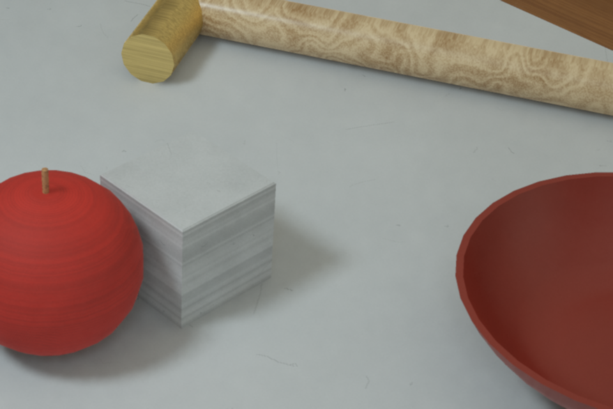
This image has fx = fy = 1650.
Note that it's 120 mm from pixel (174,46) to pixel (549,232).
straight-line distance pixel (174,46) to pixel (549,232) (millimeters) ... 120
